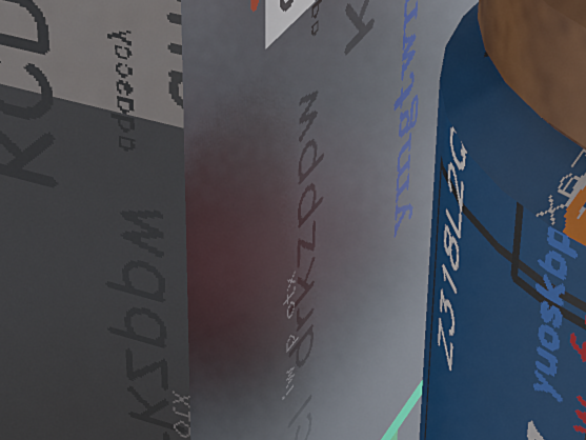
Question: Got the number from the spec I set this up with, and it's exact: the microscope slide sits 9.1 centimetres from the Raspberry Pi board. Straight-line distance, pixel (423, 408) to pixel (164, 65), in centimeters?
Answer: 4.8cm.

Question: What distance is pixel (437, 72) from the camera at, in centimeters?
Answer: 28.5cm.

